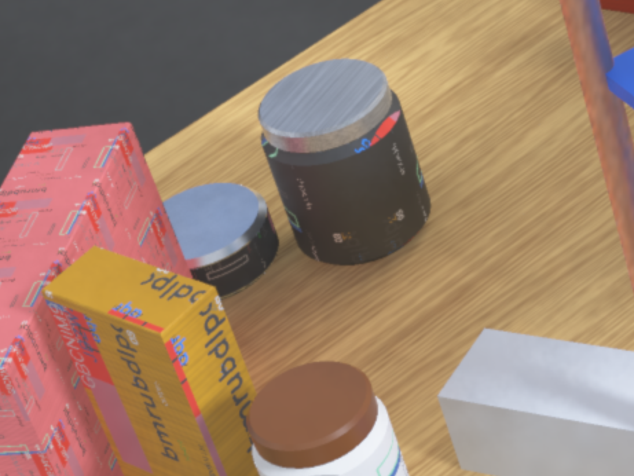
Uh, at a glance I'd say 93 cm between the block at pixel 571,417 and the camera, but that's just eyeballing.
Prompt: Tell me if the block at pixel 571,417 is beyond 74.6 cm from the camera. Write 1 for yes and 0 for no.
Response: 1

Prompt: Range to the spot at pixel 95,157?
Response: 122.1 cm.

